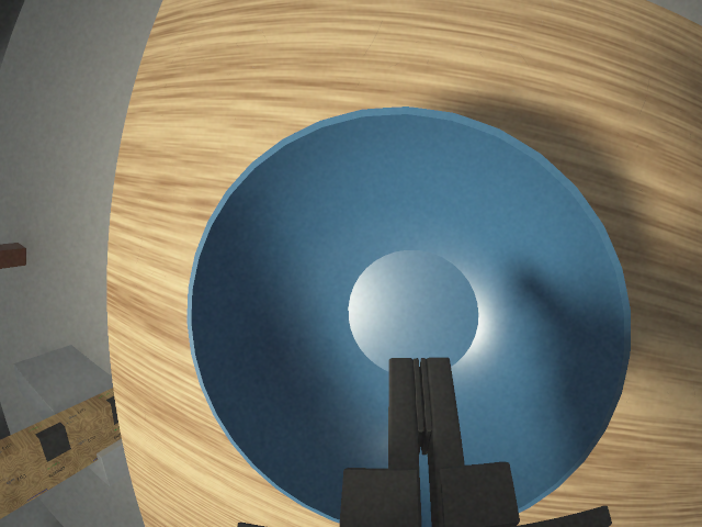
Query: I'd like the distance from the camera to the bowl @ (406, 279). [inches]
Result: 8 in.
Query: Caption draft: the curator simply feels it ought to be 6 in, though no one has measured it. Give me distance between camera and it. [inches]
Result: 8 in.
